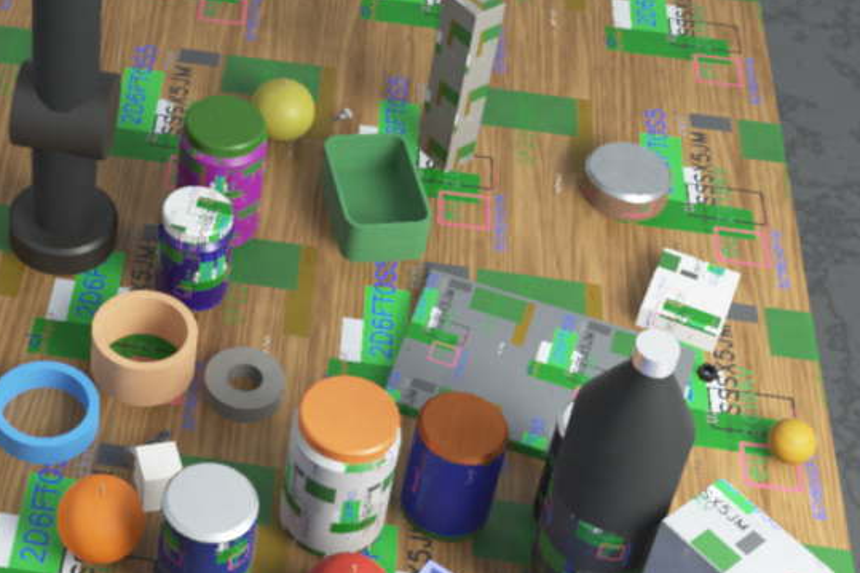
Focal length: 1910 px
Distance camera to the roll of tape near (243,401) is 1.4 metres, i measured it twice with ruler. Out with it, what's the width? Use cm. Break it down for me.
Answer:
Depth = 140.0 cm (given)
Edges: (204, 381), (283, 388)
Apparent size = sqrt((283 - 204)**2 + (388 - 381)**2) = 79 px
Actual size = depth * apparent size / focal length = 140.0 * 79 / 1910 = 5.8 cm
